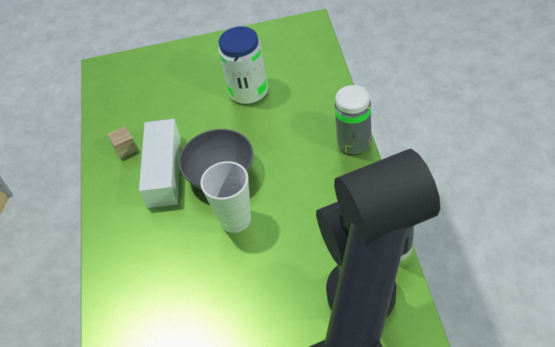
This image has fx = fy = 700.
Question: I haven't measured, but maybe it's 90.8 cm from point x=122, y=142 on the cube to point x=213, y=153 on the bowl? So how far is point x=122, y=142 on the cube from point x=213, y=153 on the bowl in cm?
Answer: around 17 cm

